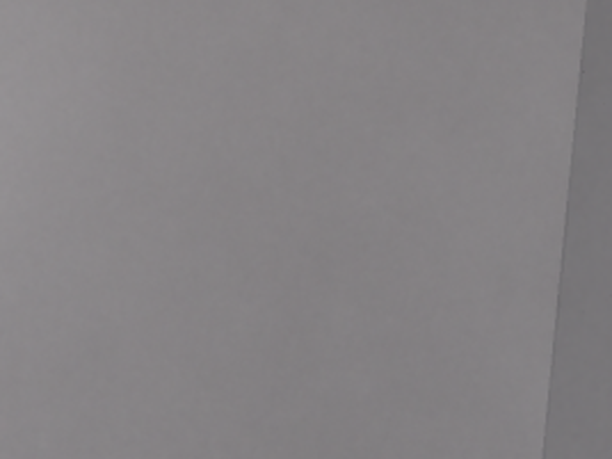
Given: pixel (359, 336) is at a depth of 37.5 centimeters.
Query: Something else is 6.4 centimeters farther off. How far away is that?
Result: It works out to 43.9 centimeters.
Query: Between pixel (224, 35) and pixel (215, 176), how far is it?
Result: Straight line: 4.3 centimeters.
